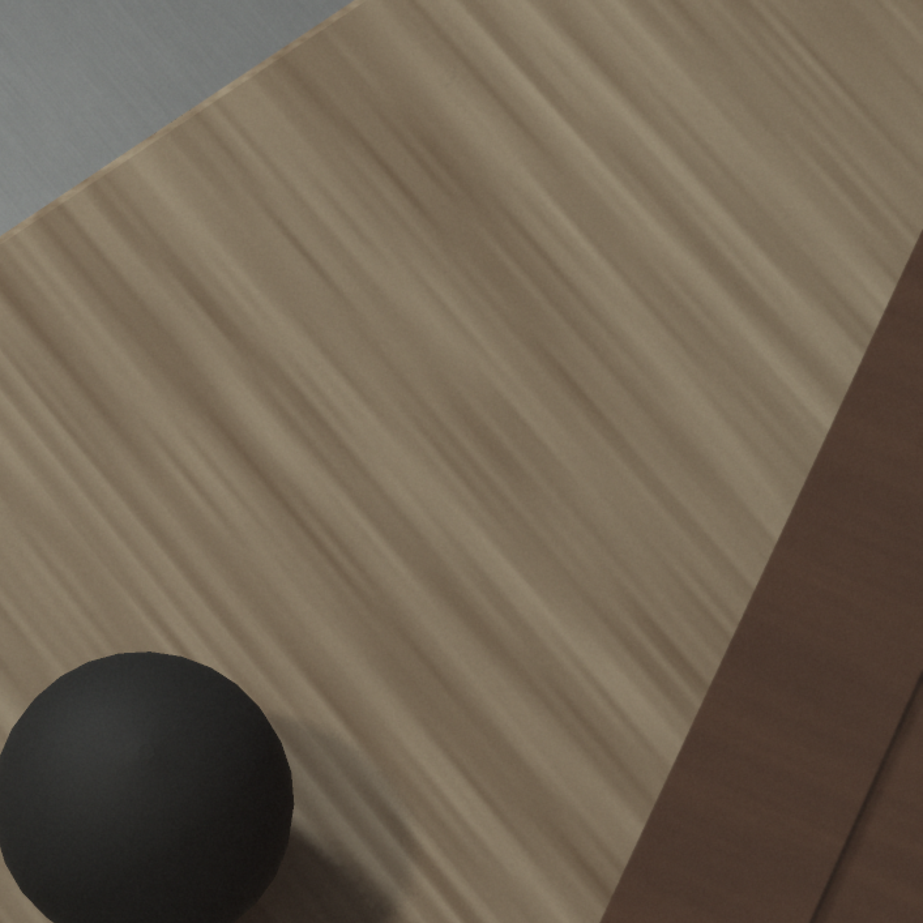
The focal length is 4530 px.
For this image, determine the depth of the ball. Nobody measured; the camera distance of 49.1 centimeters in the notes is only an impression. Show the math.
True size ≈ 4.2 cm
Endpoints: (37, 908), (249, 697)
Apparent size = √((249 - 37)² + (908 - 697)²) = 299 px
Depth = focal length × true size / apparent size = 4530 × 4.2 / 299 = 63.6 cm
